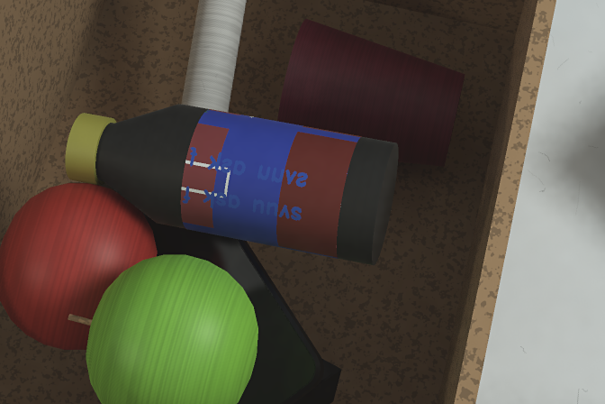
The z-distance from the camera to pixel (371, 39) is 820 millimetres.
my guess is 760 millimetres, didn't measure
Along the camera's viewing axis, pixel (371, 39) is 820 millimetres out.
